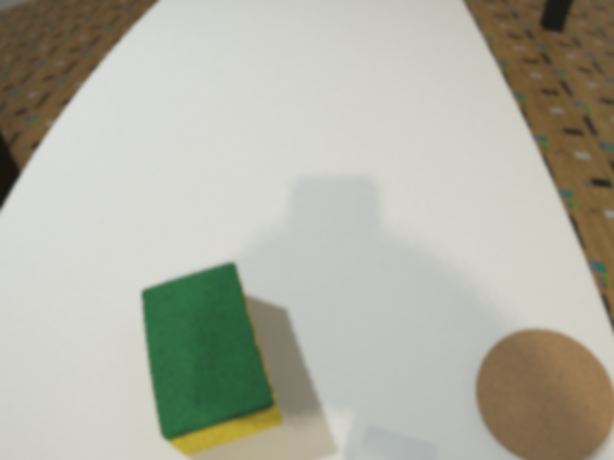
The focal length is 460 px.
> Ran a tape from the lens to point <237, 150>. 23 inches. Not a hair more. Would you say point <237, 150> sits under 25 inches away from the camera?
Yes
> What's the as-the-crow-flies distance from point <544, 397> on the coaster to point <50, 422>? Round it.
Roughly 17 inches
